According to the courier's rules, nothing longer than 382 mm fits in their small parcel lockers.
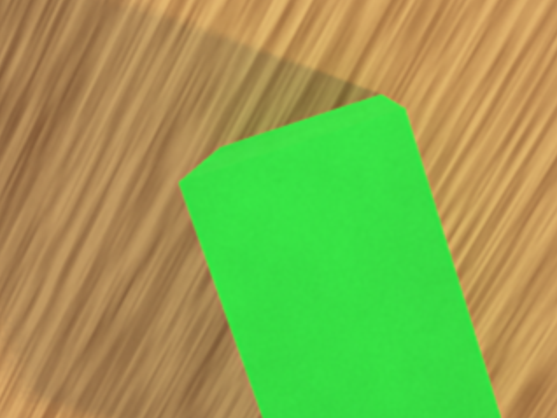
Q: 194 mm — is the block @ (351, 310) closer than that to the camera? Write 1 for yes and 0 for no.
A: 1
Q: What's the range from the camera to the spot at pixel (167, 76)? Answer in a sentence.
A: The spot at pixel (167, 76) is at a depth of 209 mm.
